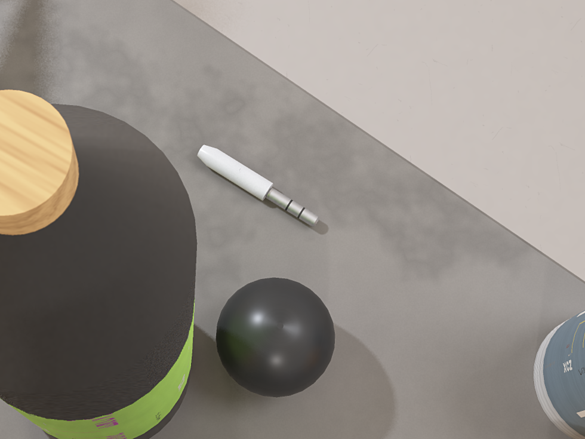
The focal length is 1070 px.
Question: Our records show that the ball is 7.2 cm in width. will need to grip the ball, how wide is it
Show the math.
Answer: Physical span ~ 7.2 cm (your figure)
There's nothing to calculate: the width is 7.2 cm.
